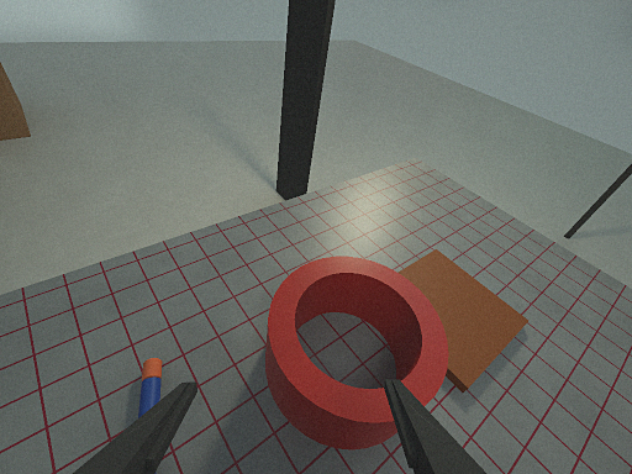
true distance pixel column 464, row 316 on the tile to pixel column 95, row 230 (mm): 1671
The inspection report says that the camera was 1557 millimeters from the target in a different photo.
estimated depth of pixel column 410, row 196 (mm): 381
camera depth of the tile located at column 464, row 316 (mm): 248
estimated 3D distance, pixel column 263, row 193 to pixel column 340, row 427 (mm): 1766
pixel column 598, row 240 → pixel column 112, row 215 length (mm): 2855
